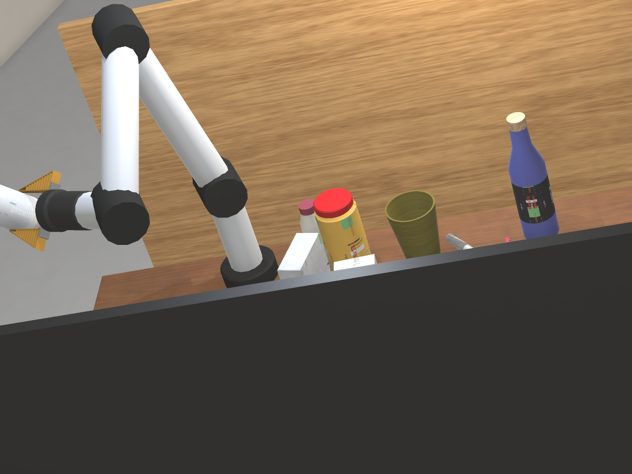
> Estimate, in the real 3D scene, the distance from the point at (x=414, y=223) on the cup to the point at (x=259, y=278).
It's about 0.29 metres.
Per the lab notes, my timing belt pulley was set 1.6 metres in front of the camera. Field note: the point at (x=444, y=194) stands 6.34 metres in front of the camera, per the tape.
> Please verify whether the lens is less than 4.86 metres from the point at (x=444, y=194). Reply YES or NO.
NO
